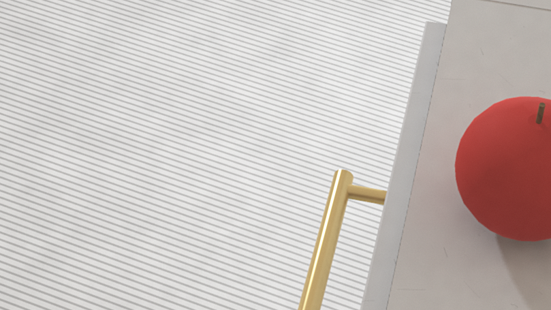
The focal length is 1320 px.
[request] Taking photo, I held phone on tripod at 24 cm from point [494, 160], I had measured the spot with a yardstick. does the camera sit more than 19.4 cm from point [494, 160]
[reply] Yes
